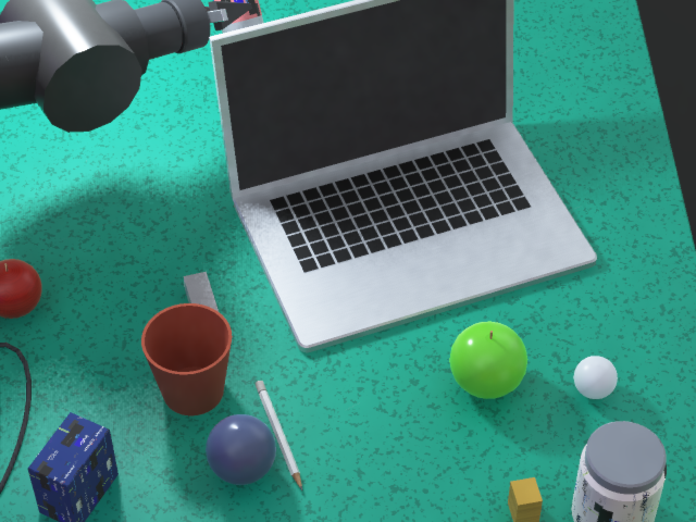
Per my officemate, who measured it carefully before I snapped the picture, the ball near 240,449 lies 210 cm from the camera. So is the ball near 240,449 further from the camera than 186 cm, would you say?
Yes
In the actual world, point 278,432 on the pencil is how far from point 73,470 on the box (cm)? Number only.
29
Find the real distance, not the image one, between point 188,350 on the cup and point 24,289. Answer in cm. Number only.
25
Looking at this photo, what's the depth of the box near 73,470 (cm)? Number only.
205
